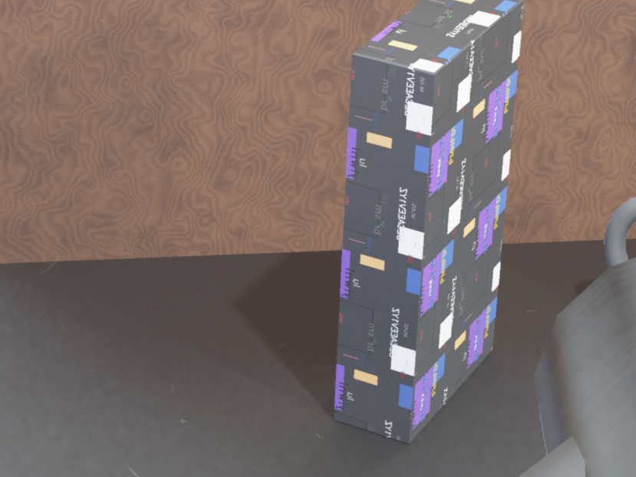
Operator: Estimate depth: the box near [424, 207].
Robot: About 88.7 centimetres.
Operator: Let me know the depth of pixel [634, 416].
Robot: About 56.9 centimetres.
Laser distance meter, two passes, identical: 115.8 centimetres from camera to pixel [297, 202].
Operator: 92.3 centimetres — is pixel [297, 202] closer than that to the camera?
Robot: No.
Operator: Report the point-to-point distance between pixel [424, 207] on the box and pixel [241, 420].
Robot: About 13.4 centimetres.
